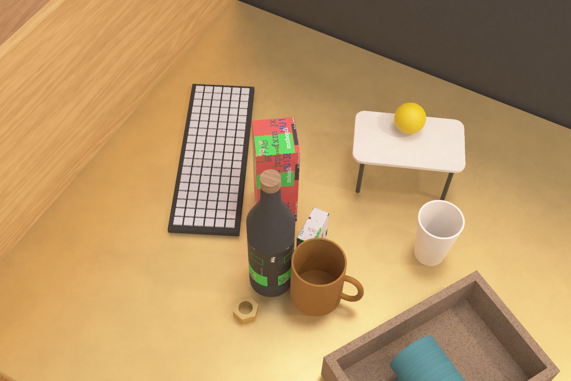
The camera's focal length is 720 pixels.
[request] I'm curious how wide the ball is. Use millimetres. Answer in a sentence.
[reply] It's about 55mm across.
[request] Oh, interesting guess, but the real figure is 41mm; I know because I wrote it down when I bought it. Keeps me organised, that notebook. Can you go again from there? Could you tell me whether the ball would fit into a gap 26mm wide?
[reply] nope
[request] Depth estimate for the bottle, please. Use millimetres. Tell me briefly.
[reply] 799mm.
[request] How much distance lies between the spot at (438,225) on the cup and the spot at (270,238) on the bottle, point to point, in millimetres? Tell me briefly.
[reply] 257mm
